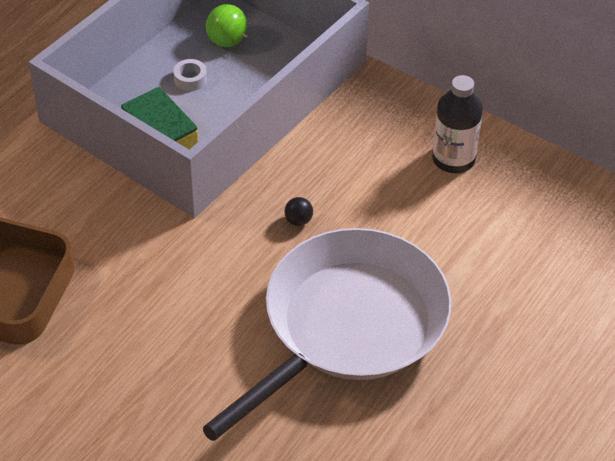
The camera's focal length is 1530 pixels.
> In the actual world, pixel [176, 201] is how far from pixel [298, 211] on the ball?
0.6 feet.
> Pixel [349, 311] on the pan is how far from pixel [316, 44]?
1.3 feet.
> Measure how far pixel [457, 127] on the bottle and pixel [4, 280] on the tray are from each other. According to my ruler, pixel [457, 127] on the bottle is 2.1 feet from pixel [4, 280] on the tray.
2.1 feet.
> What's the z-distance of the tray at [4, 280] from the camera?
6.6 feet.
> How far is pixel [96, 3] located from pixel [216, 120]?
4.9 feet.
